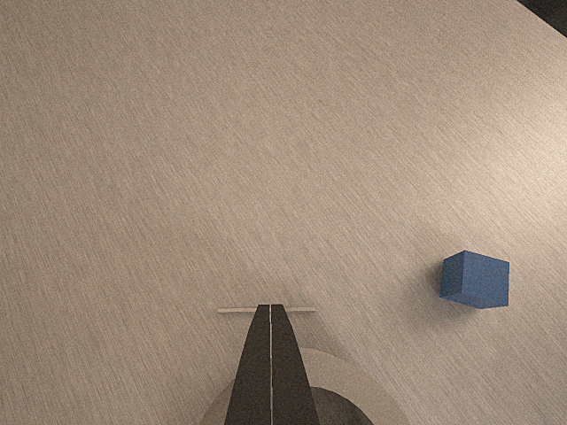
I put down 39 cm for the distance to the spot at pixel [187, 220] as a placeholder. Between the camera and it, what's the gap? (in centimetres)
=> 21.9 cm.
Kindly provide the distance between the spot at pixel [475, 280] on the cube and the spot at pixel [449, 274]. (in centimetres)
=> Around 1.8 cm.
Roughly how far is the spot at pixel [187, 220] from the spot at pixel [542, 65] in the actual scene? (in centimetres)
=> Approximately 33.5 cm.
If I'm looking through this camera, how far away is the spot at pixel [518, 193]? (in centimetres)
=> Around 23 cm.
